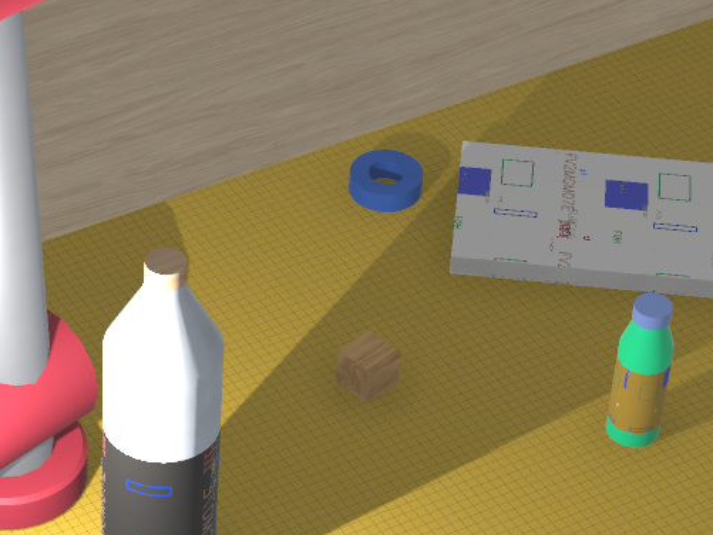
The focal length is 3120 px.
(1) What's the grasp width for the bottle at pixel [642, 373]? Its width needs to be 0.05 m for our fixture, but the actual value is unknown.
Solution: approximately 0.04 m
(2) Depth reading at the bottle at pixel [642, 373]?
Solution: approximately 2.47 m
